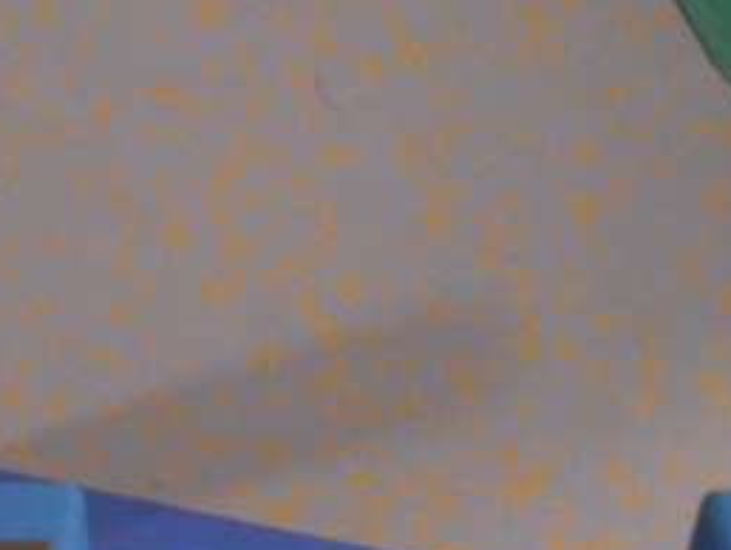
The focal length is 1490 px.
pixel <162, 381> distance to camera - 28 centimetres
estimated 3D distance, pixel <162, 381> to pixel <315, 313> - 3.2 centimetres
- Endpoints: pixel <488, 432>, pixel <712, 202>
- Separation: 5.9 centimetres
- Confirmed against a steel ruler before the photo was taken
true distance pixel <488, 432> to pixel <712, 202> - 5.9 centimetres
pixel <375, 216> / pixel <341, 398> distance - 3.5 centimetres
